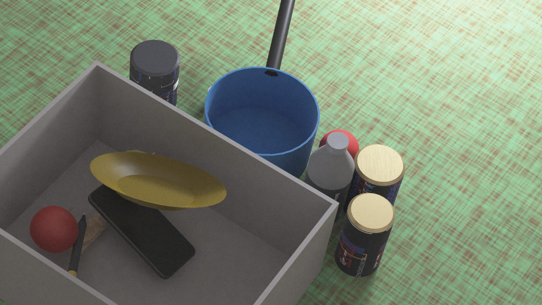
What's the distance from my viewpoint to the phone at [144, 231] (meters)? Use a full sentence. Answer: The range from the camera to the phone at [144, 231] is 1.61 m.
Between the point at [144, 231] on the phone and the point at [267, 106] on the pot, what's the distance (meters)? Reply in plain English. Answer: Straight-line distance, the point at [144, 231] on the phone to the point at [267, 106] on the pot: 0.32 m.
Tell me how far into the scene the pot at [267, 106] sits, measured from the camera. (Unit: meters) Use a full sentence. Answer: The range from the camera to the pot at [267, 106] is 1.82 m.
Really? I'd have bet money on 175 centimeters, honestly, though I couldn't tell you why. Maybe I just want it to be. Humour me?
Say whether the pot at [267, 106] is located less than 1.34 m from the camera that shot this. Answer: no
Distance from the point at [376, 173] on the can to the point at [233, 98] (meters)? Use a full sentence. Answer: Between the point at [376, 173] on the can and the point at [233, 98], the distance is 0.28 m.
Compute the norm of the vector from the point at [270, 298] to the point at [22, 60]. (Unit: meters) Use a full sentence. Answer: The vector from the point at [270, 298] to the point at [22, 60] has a length of 0.64 m.
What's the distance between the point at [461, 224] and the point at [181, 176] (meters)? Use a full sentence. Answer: The distance from the point at [461, 224] to the point at [181, 176] is 0.44 m.
